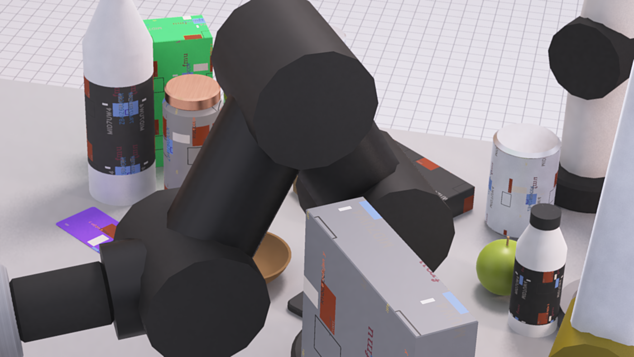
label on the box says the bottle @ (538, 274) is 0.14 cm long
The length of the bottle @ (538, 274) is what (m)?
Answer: About 0.14 metres, going by the photo. Is 0.14 cm a typo?
